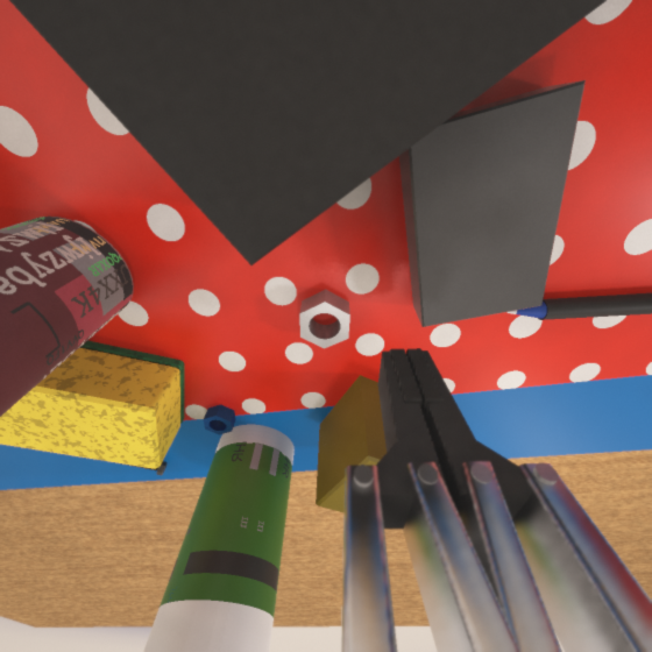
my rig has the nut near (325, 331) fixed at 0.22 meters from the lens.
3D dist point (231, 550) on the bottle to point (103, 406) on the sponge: 0.14 meters
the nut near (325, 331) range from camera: 0.22 meters
